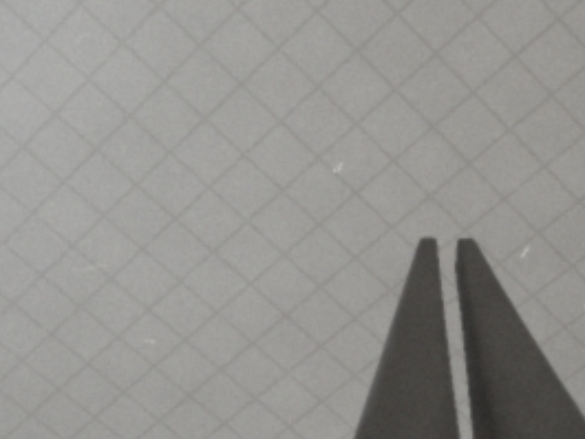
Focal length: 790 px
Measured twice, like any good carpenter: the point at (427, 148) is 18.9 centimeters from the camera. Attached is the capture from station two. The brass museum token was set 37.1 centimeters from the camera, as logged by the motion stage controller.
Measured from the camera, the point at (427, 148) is 18.9 centimeters away.
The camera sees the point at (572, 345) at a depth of 20.9 centimeters.
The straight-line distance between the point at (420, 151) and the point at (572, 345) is 6.9 centimeters.
